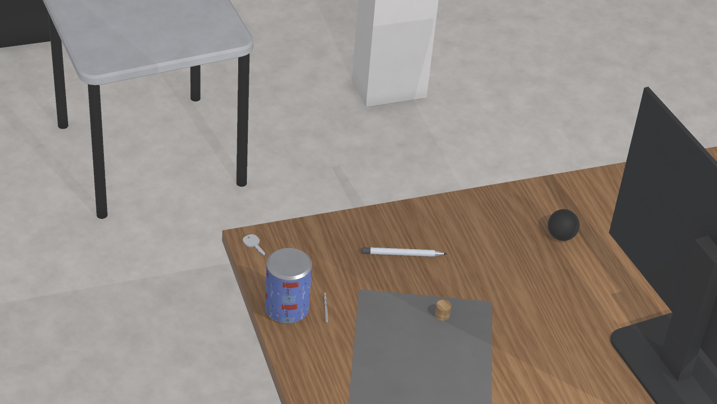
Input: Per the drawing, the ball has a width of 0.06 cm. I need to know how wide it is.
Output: 0.06 cm can't be right. It looks like about 0.06 metres.
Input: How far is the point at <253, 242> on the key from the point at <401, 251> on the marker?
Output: 0.26 metres
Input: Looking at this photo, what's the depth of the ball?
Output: 2.68 metres
